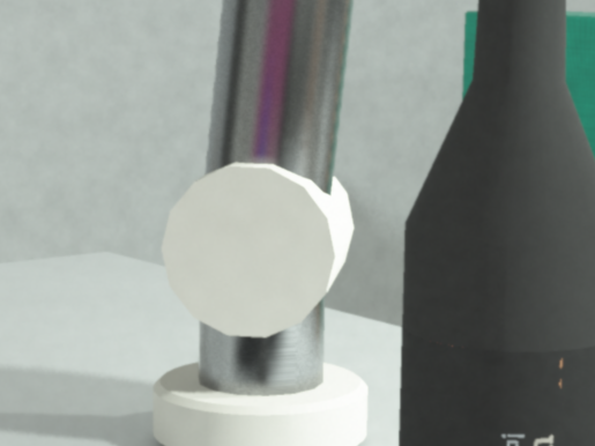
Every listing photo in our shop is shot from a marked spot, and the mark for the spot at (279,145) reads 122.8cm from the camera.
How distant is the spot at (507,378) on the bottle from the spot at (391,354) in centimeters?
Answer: The 3D distance between the spot at (507,378) on the bottle and the spot at (391,354) comes to 88cm.
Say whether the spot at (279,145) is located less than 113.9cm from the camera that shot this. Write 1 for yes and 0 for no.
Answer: 0
